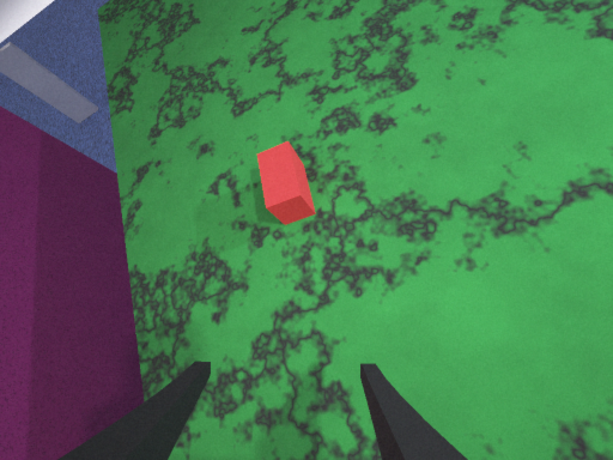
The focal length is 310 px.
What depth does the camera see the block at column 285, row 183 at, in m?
0.25 m
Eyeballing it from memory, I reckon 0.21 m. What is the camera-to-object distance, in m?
0.25 m
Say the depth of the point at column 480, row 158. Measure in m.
0.24 m
